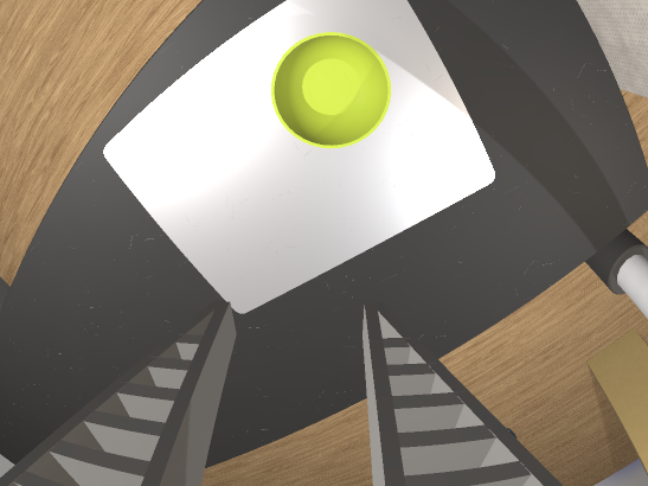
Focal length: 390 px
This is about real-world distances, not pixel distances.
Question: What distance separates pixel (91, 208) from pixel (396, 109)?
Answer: 0.393 metres

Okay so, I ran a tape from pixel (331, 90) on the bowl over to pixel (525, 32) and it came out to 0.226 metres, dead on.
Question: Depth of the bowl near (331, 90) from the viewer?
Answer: 0.375 metres

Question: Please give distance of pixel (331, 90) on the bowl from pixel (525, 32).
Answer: 0.226 metres

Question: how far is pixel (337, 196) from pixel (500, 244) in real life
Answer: 0.223 metres

